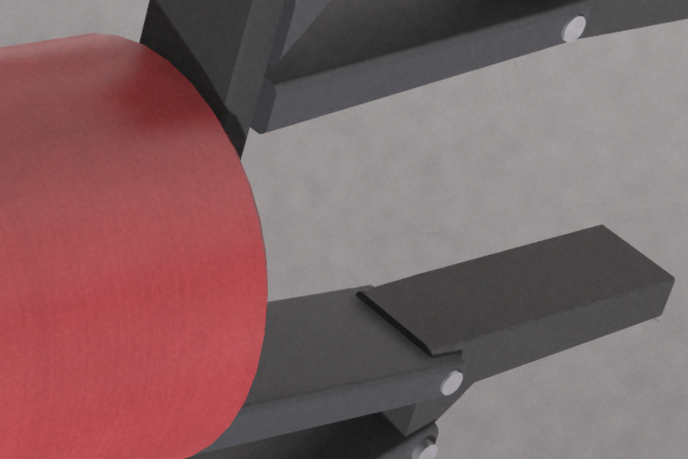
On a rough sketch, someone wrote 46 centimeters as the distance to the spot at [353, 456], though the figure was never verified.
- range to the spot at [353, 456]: 40 centimeters
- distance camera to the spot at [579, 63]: 68 centimeters
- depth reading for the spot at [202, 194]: 31 centimeters
